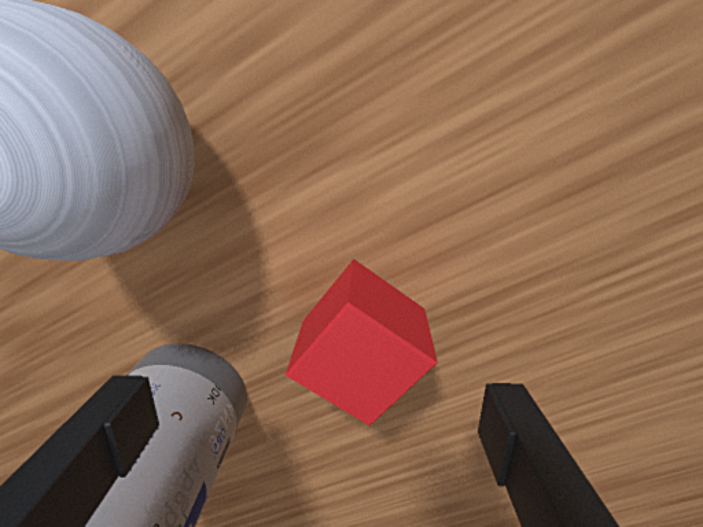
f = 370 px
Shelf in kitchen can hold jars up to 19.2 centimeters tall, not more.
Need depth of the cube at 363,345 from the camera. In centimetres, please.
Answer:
~11.7 centimeters
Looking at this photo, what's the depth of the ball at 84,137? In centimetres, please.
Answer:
~7.8 centimeters
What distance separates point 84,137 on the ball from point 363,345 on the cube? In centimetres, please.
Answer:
~8.9 centimeters
